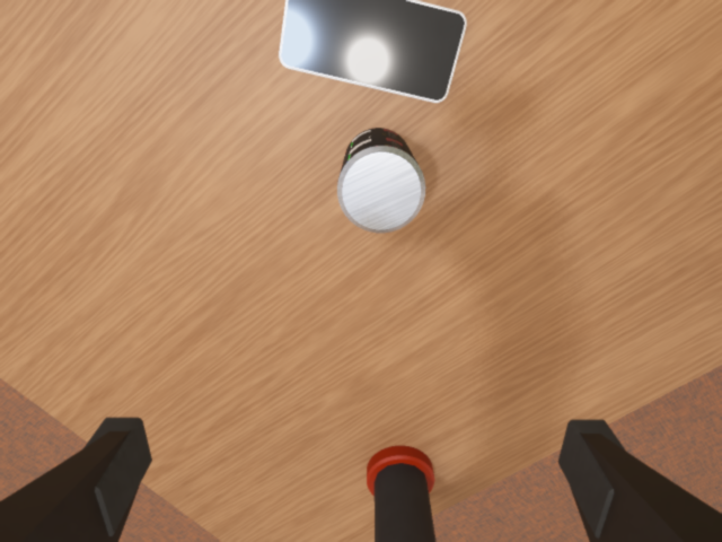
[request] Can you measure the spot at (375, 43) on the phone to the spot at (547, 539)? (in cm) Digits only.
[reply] 189.2
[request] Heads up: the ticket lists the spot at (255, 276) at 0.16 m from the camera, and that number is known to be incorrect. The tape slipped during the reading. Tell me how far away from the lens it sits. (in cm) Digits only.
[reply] 49.7
